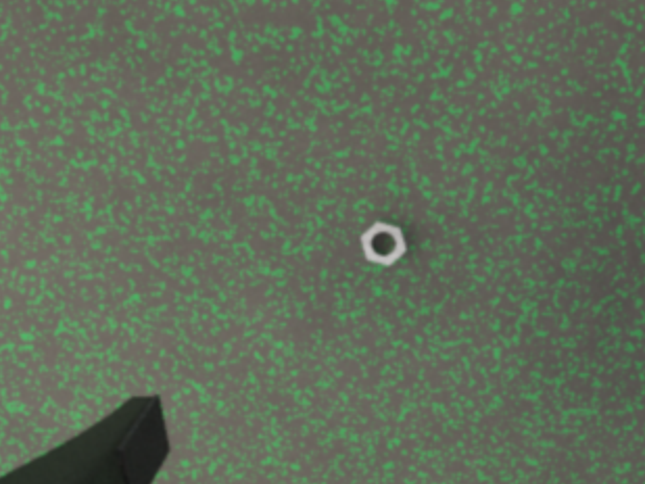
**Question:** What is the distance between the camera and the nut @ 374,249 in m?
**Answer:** Depth: 0.254 meters.

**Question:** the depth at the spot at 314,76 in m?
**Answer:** The depth is 0.245 meters.

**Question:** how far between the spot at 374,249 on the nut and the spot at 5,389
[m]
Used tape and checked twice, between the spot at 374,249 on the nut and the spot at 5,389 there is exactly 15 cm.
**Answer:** You said it's 0.15 meters.

